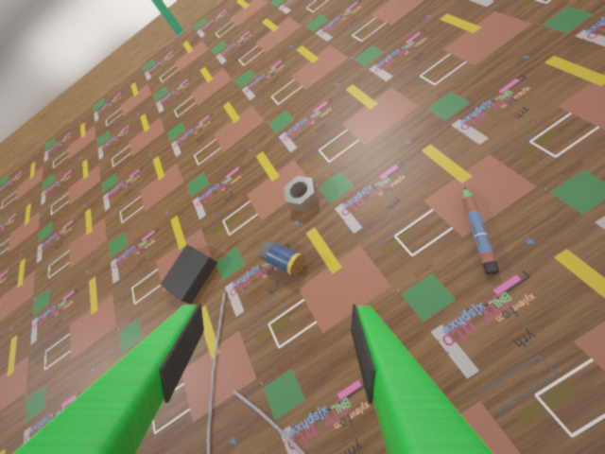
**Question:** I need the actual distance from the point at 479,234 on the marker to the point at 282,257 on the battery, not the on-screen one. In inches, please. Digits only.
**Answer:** 7.8

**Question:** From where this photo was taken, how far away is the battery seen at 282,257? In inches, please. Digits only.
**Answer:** 13.1

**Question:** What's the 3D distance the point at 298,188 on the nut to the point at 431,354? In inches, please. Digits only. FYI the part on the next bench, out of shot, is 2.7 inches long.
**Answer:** 9.4

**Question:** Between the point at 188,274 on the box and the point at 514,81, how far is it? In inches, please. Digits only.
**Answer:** 18.1

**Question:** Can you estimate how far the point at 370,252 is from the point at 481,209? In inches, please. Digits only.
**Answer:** 4.7

